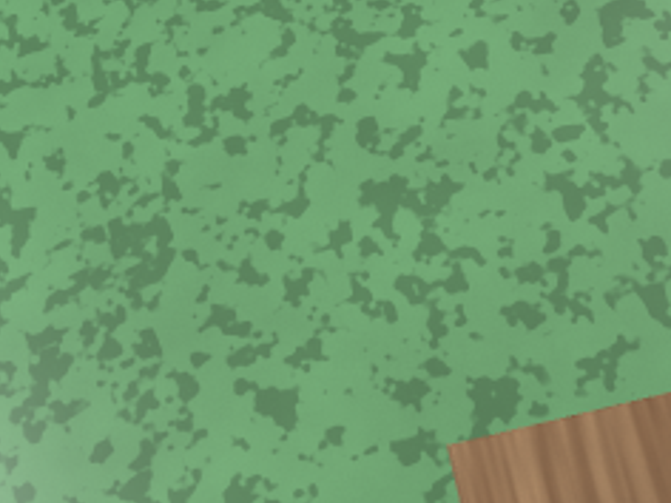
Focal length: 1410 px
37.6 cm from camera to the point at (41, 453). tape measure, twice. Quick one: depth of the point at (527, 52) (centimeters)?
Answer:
That's 39.7cm.
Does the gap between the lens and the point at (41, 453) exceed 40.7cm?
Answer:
No.
